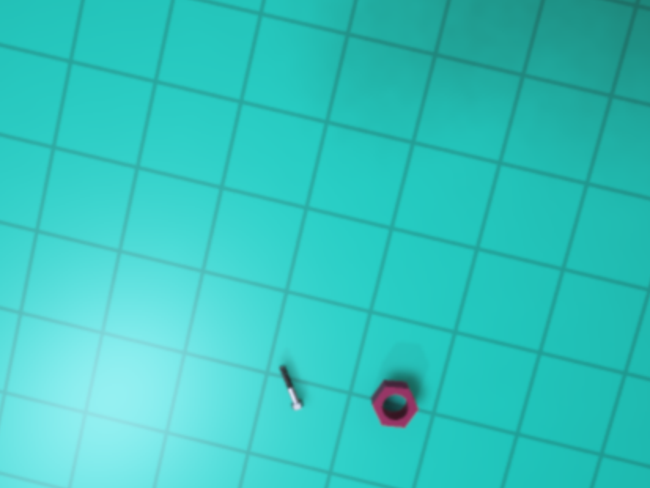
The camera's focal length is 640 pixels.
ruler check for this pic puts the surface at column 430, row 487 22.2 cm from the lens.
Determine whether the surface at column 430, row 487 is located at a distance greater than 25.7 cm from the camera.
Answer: no
